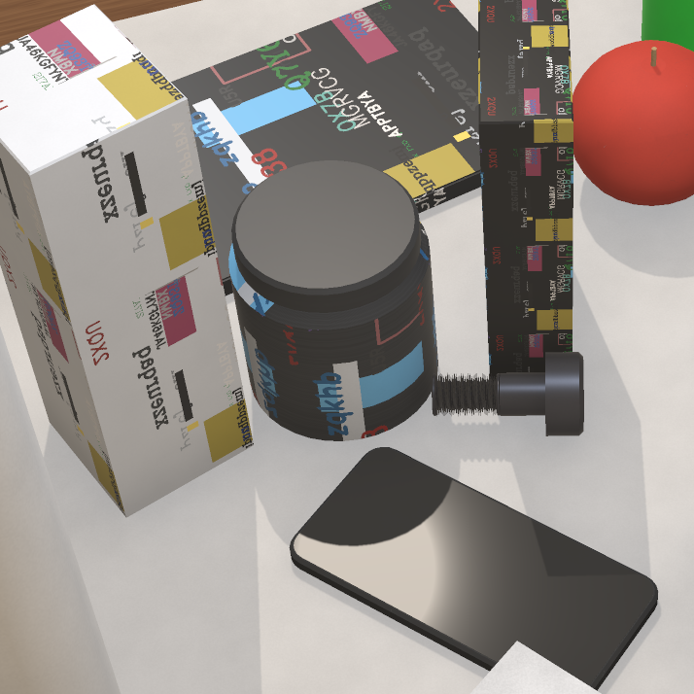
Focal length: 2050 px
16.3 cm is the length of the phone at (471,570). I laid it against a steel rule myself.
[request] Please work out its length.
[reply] 16.3 cm
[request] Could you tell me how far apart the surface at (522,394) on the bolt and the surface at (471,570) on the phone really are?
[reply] 9.4 cm
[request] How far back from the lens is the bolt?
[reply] 98.8 cm
